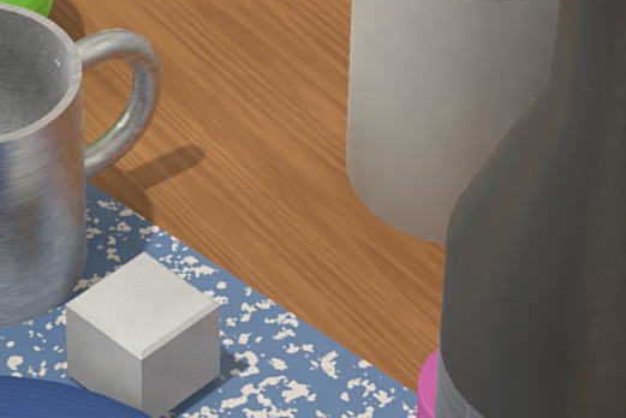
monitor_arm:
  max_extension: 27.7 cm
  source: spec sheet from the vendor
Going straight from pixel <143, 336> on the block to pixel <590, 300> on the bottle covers 25 cm.
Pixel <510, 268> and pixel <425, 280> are 28.3 cm apart.
